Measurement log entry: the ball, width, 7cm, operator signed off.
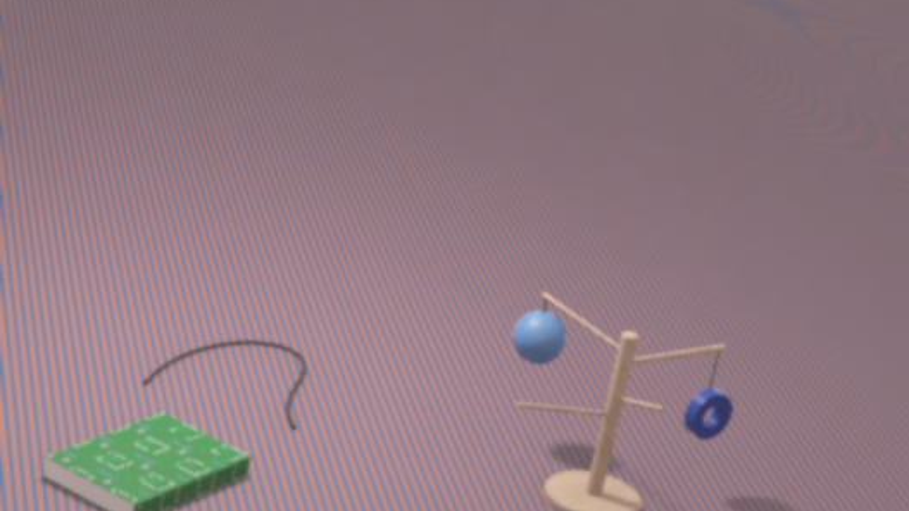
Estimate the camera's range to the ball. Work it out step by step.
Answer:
Physical span ≈ 7.0 cm (as stated)
Endpoints: (513, 337), (564, 337)
Span in the image = 564 - 513 = 51 px
Focal length ≈ 2510 px
Distance from the camera = focal length * physical span / span in the image = 2510 * 7.0 / 51 = 344.5 cm
